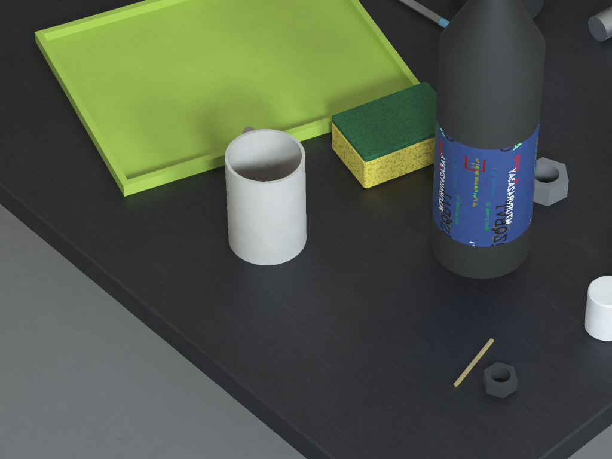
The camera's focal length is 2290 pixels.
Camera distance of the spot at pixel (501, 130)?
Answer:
6.2 feet.
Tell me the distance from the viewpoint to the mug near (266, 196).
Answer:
6.5 feet.
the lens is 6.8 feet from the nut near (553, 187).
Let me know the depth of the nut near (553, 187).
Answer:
6.8 feet.
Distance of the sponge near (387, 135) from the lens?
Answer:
6.9 feet.
